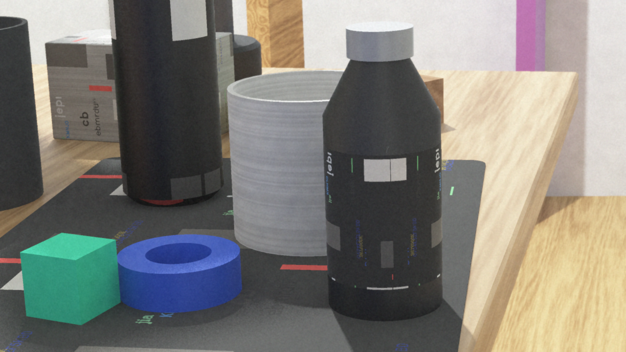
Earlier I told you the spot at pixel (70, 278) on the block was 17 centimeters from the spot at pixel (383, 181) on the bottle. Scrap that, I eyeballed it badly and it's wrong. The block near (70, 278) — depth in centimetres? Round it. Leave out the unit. 57
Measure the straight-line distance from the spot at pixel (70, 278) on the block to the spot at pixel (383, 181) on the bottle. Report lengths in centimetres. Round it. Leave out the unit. 15
